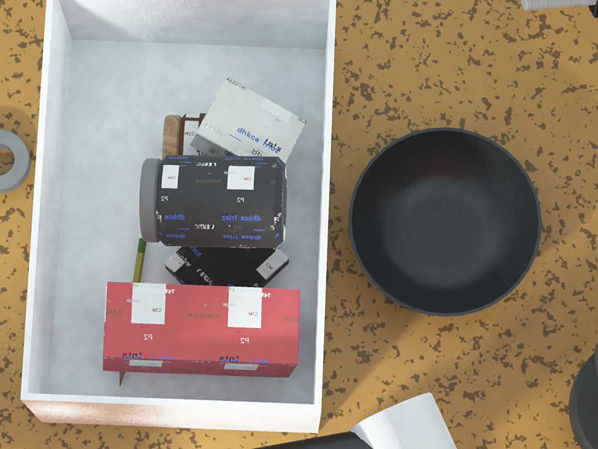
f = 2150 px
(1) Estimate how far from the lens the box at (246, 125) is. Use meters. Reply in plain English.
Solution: The depth is 1.97 m.
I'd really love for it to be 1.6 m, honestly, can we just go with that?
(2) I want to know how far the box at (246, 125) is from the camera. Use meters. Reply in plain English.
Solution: Estimated at 1.97 m.
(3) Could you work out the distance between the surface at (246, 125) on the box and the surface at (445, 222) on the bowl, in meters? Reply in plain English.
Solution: The distance is about 0.23 m.
